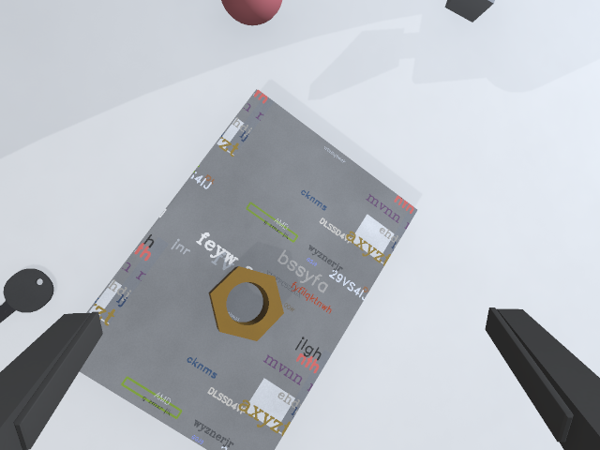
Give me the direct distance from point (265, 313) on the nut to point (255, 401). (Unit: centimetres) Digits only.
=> 5.7
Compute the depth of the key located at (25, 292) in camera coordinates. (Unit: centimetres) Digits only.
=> 26.8
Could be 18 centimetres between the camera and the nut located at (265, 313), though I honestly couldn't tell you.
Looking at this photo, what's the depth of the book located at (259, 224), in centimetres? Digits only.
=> 29.2
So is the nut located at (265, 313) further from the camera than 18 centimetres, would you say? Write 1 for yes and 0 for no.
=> 1
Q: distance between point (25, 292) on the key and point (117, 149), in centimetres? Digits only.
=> 10.2
